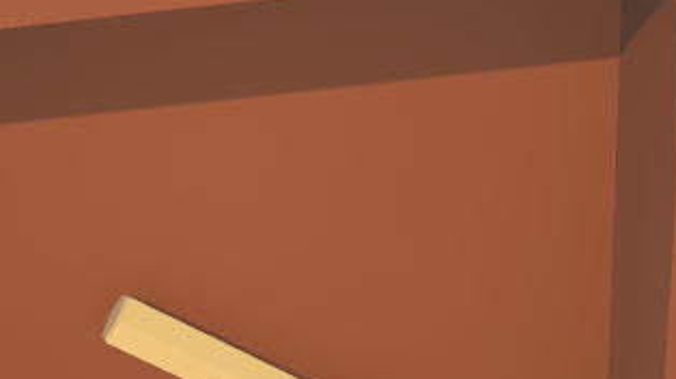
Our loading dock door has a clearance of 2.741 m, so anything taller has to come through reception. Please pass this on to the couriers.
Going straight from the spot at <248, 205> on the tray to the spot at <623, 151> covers 0.043 m.
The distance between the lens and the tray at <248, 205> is 0.125 m.
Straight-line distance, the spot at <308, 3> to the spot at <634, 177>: 0.04 m.
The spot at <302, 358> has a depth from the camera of 0.135 m.
